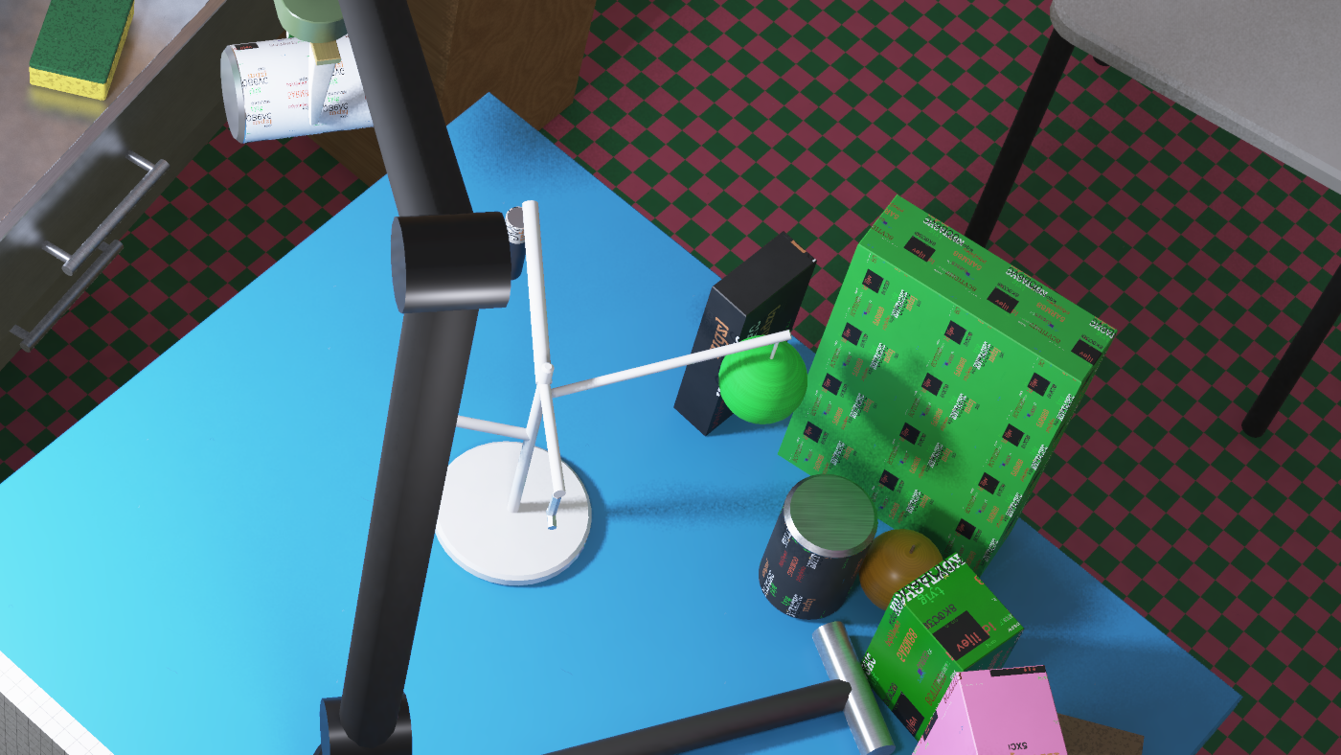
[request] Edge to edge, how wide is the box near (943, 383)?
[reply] 0.2 m.
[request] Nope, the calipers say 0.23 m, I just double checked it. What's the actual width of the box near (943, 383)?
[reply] 0.23 m.
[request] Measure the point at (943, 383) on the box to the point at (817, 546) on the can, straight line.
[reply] 0.18 m.
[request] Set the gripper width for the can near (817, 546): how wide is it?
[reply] 0.08 m.
